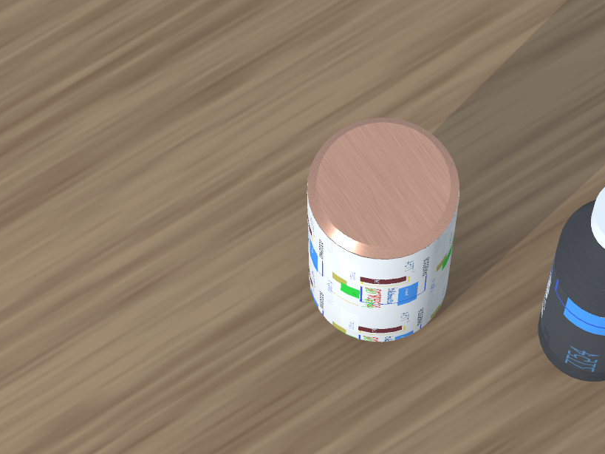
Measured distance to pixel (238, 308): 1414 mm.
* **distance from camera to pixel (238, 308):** 1414 mm
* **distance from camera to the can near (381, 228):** 1269 mm
